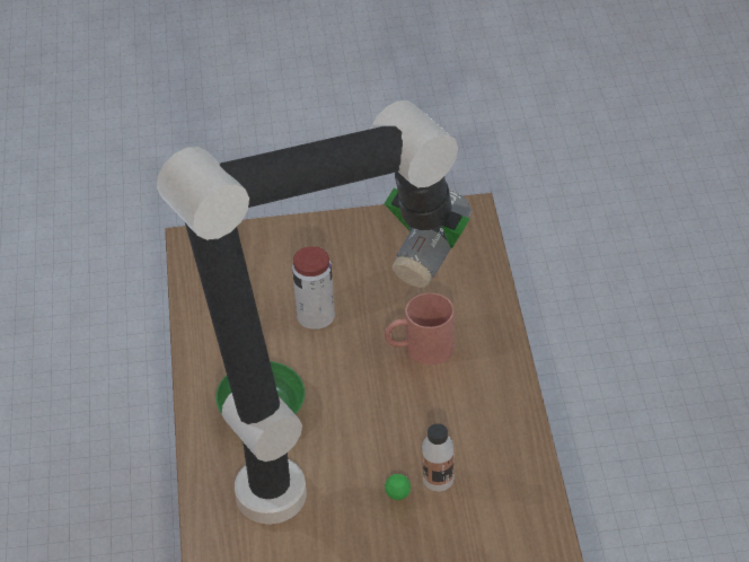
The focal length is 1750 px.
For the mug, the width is 0.09 metres.
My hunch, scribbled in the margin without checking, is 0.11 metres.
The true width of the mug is 0.09 metres.
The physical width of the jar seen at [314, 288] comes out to 0.06 metres.
